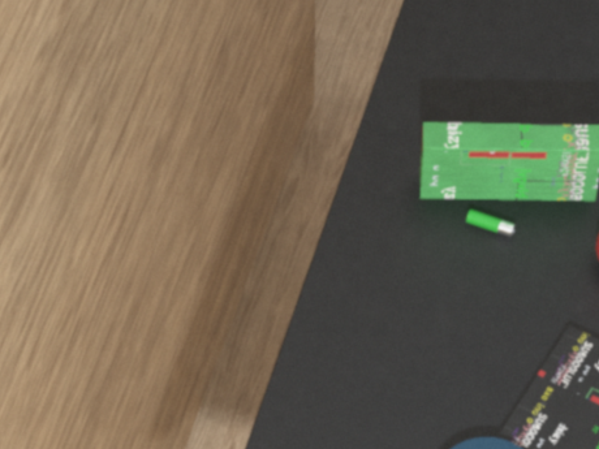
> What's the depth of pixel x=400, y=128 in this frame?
8.9 ft
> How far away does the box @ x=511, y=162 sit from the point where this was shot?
8.6 ft
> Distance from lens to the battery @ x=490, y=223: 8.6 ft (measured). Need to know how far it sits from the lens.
8.6 ft
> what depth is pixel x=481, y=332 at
8.4 ft
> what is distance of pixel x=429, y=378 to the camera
8.3 ft
